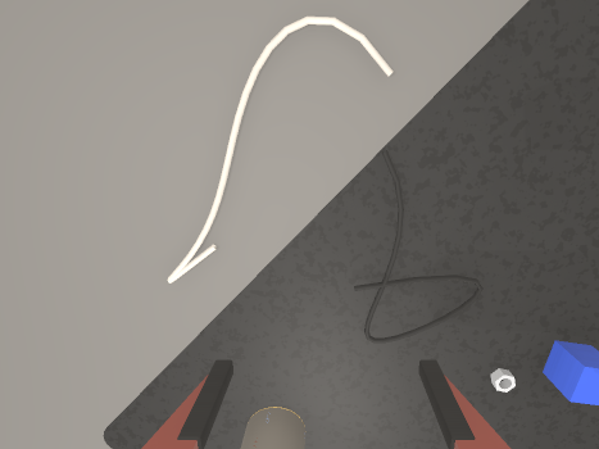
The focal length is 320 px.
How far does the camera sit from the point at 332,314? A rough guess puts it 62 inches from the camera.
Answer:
10.4 inches from the camera.
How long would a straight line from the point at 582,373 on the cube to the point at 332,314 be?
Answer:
7.6 inches or so.
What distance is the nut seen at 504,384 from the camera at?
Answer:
Looks like 10.4 inches.
